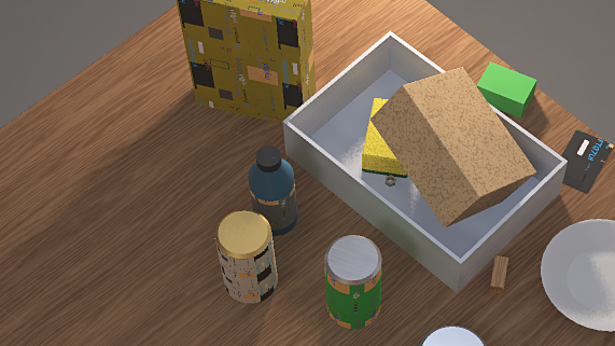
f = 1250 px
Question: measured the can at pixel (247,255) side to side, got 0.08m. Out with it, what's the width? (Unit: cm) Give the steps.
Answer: Actual size = 8.0 cm (given)
There's nothing to calculate: the width is 8.0 cm.
